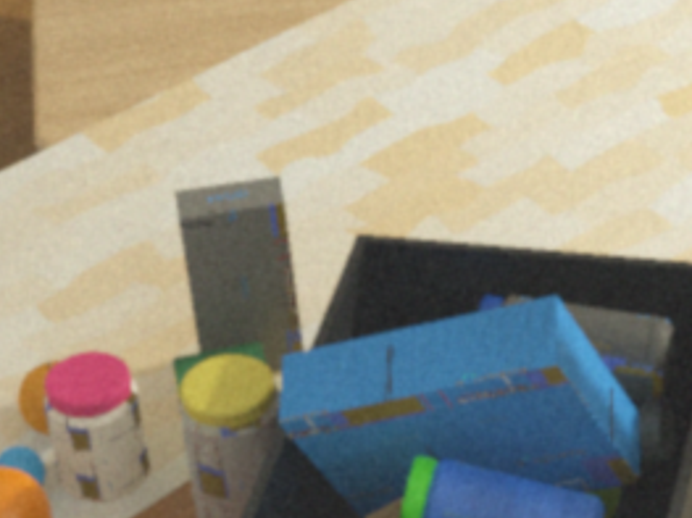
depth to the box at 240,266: 2.39 m
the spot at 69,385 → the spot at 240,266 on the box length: 0.18 m
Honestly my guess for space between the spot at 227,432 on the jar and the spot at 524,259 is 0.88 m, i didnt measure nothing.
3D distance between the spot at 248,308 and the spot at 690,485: 0.49 m
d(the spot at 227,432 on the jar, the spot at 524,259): 0.26 m
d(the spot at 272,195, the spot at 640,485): 0.37 m
